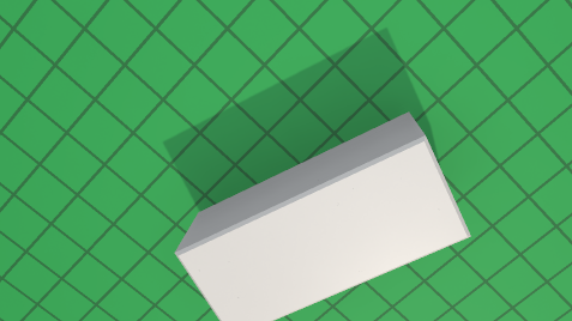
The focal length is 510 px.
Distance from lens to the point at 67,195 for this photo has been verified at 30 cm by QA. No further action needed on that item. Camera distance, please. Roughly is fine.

30 cm.

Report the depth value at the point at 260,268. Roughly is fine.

About 25 cm.

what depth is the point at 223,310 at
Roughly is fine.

About 26 cm.

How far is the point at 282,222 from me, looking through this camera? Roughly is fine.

About 24 cm.

